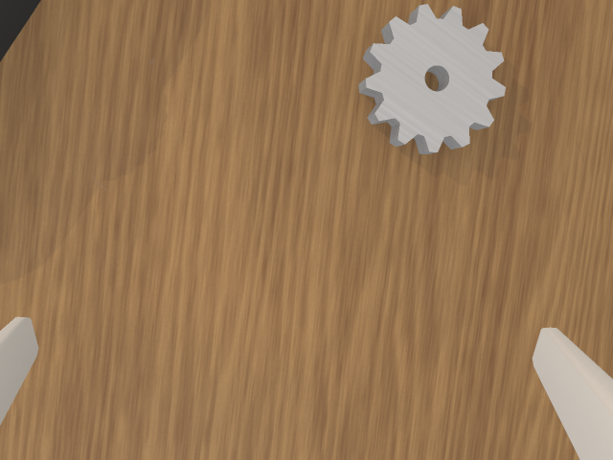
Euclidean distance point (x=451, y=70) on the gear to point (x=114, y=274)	4.6 inches
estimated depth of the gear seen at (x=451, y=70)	6.4 inches
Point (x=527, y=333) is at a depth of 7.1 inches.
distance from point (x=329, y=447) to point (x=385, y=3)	5.5 inches
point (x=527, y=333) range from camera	7.1 inches
